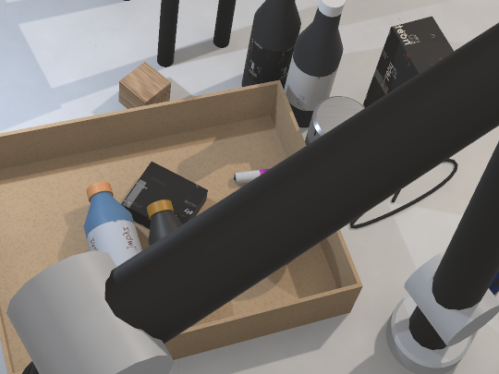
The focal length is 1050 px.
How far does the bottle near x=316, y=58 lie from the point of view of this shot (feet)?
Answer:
4.2 ft
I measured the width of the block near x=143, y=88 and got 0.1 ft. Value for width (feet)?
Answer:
0.1 ft
